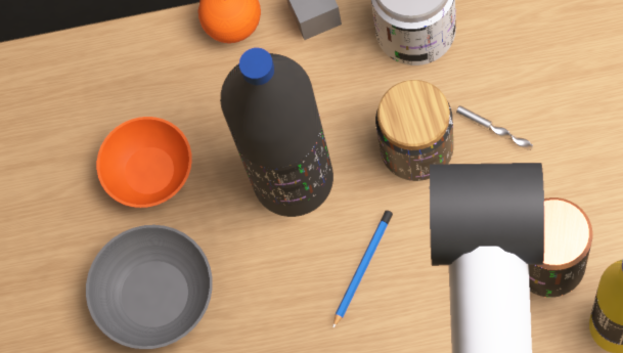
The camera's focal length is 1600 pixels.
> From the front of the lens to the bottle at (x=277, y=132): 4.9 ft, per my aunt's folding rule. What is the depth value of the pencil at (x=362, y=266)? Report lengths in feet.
5.5
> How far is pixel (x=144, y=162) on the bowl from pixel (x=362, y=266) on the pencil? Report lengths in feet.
0.9
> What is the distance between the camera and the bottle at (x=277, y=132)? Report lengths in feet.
4.9
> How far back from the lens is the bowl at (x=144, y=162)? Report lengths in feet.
5.7
